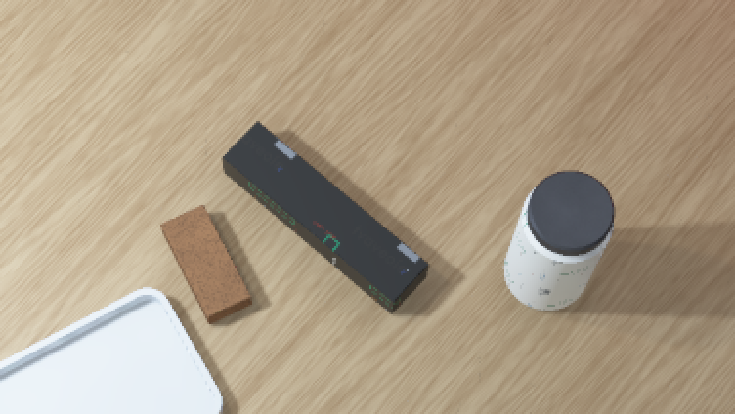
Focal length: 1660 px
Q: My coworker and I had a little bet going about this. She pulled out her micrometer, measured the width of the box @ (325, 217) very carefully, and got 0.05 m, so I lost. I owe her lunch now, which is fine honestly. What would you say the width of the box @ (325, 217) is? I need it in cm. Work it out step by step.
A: Actual size ≈ 5.0 cm (your figure)
So the width is 5.0 cm.
